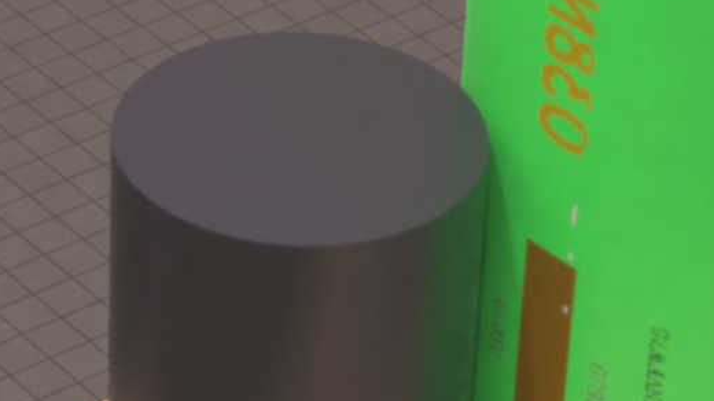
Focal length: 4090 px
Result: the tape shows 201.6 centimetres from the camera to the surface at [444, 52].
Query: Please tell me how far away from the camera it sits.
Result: 201.6 centimetres
